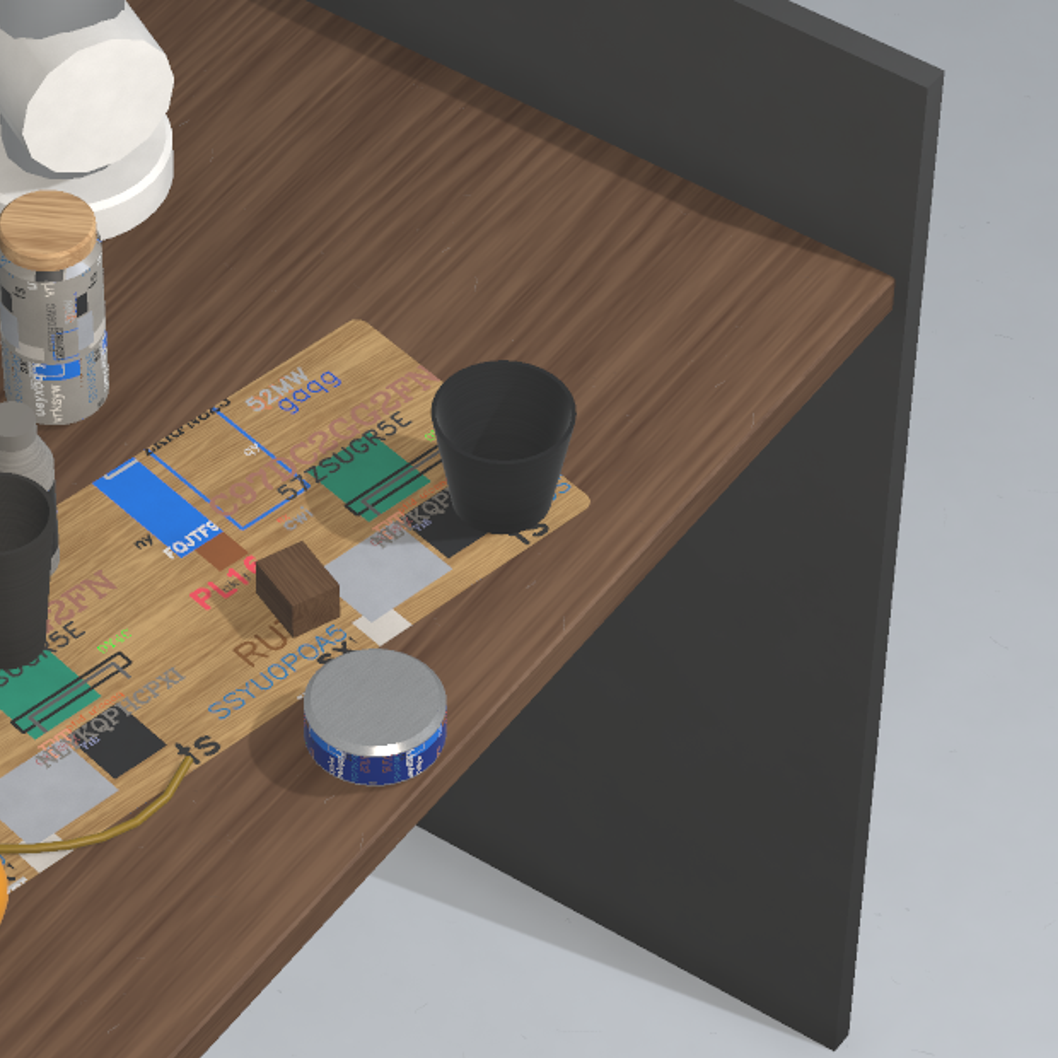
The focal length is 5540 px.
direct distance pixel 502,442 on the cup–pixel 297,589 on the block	0.18 metres.
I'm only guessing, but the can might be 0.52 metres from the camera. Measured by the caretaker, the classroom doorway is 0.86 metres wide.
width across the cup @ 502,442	0.08 metres.
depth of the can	3.27 metres.
